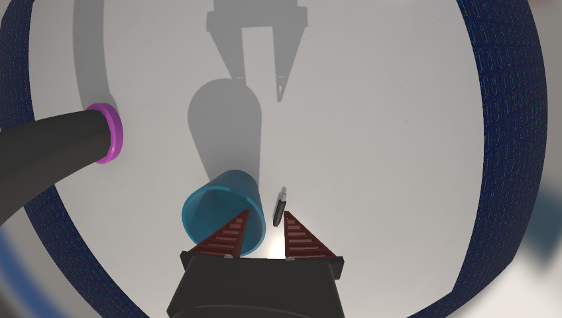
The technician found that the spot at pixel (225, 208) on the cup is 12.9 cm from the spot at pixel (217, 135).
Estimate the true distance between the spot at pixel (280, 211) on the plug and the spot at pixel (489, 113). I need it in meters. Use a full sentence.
A string stretched from the spot at pixel (280, 211) on the plug to the spot at pixel (489, 113) would measure 2.996 meters.
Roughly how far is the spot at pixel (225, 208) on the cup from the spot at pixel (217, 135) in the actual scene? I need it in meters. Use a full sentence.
The spot at pixel (225, 208) on the cup and the spot at pixel (217, 135) are 0.129 meters apart.
